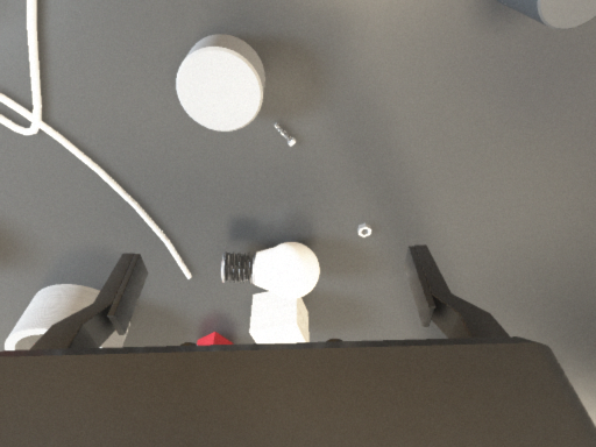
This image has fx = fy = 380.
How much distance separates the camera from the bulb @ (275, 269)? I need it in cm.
28.7 centimeters
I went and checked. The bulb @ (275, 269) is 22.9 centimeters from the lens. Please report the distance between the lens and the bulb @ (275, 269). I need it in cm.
22.9 centimeters
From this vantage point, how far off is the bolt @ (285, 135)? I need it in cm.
19.8 centimeters
